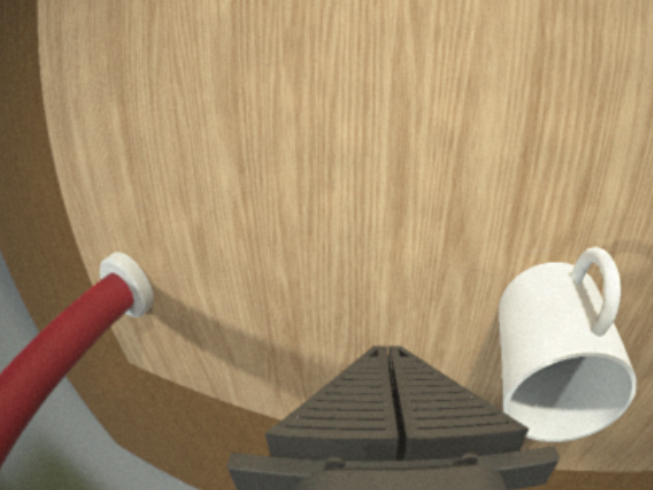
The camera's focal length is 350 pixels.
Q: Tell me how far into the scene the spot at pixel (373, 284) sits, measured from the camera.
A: approx. 29.2 cm
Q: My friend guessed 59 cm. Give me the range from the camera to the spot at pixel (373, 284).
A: approx. 29.2 cm
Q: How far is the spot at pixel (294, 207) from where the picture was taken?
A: approx. 28.6 cm
